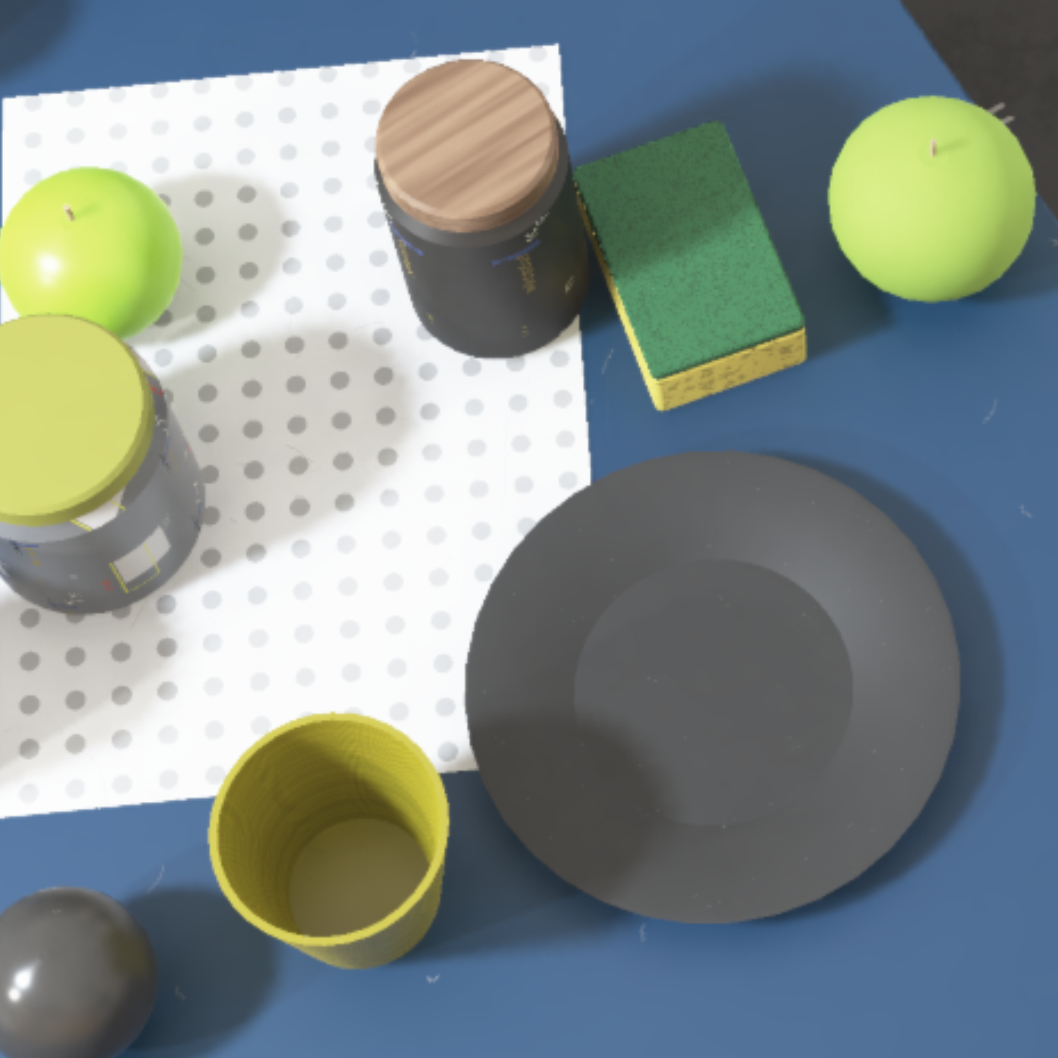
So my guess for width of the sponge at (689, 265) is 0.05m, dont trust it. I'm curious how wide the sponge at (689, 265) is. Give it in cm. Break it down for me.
Distance from the camera ≈ 132.7 cm
Edges: (611, 294), (766, 234)
Size in pixels = √((766 - 611)² + (294 - 234)²) = 166 px
Focal length ≈ 3350 px
Actual size = distance from the camera × size in pixels / focal length = 132.7 × 166 / 3350 = 6.6 cm
